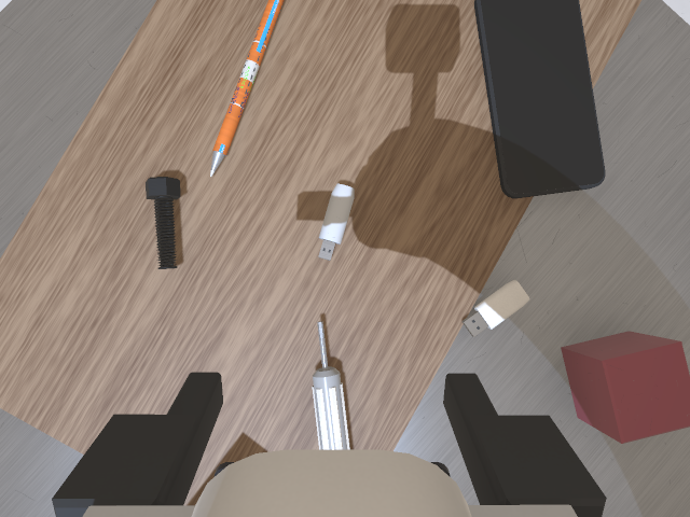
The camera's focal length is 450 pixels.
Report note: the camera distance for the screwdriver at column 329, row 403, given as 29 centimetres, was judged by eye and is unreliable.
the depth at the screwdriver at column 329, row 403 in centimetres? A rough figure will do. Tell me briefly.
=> Roughly 27 centimetres.
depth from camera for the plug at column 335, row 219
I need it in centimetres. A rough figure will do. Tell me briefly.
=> About 28 centimetres from the camera.
